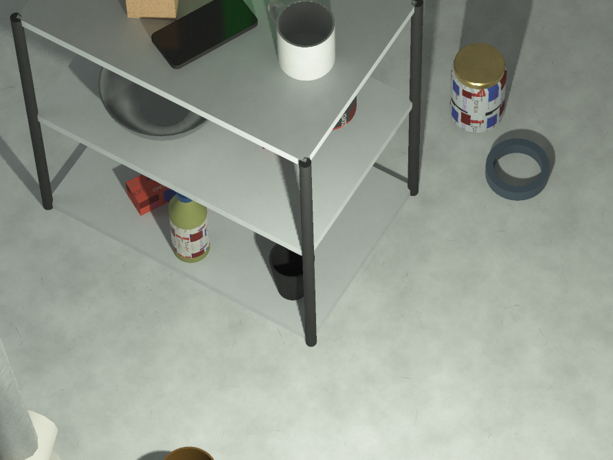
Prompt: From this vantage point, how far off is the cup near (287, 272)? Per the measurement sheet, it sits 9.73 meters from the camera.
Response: 9.73 meters from the camera.

